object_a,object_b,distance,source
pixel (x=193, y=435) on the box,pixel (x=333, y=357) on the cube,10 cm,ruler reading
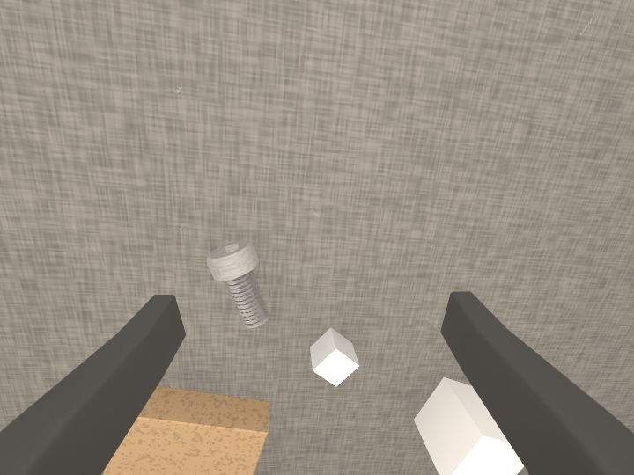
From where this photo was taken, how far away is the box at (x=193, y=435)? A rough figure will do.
17 cm

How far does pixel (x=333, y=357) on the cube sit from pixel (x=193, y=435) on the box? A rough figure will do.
10 cm

